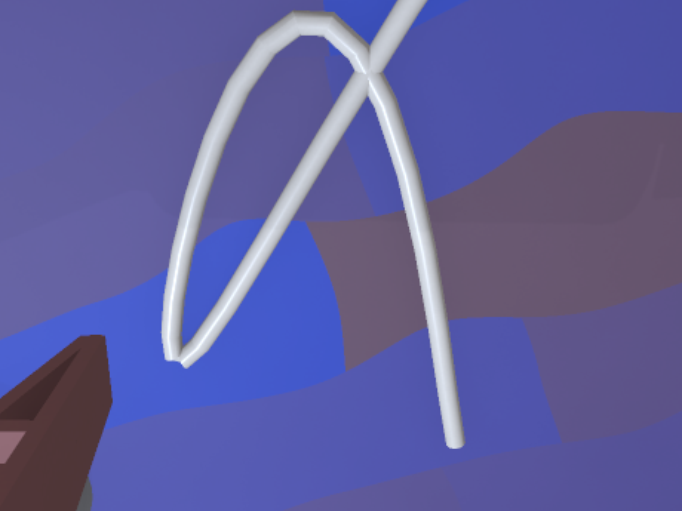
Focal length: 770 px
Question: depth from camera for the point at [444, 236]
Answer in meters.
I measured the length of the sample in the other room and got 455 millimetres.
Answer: 0.186

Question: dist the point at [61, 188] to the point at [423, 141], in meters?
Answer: 0.085

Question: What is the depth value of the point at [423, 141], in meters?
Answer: 0.176

